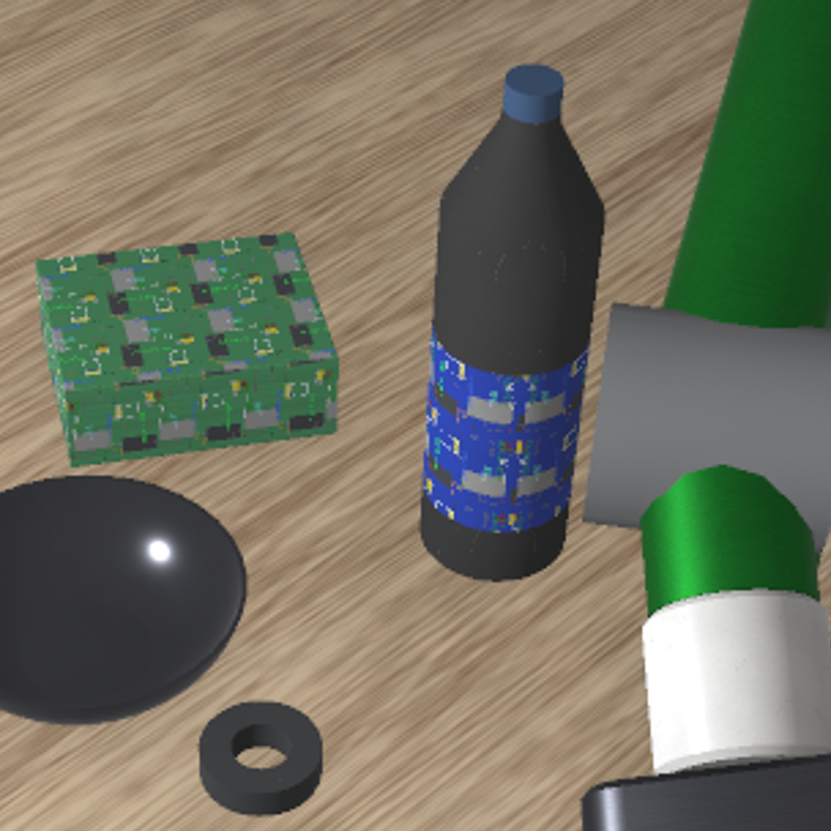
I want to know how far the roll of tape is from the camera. It's roughly 119.5 cm from the lens.
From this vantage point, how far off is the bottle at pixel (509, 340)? Maybe 121.1 cm.
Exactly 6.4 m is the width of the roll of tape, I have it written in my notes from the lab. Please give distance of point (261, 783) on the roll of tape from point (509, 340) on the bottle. I'd say 26.9 cm.
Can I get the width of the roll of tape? Roughly 6.4 cm. The 6.4 m figure must have the wrong number or unit.
